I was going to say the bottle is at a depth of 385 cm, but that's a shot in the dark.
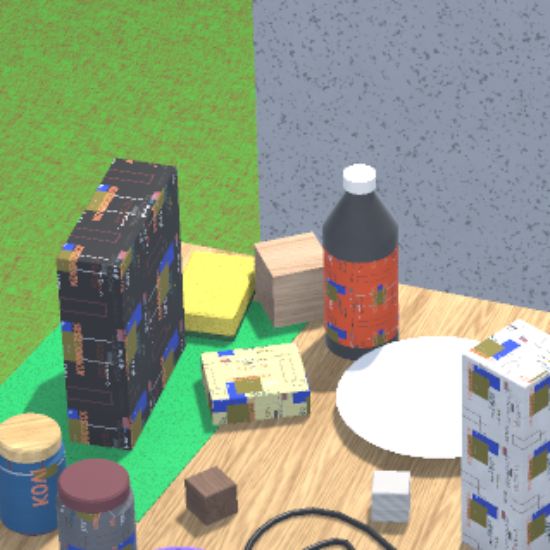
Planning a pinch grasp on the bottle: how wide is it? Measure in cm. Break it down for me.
Distance: about 322.4 cm
Endpoints: (323, 262), (397, 262)
Apparent span = 397 - 323 = 74 px
Focal length: about 3510 px
Physical span = distance * apparent span / focal length = 322.4 * 74 / 3510 = 6.8 cm
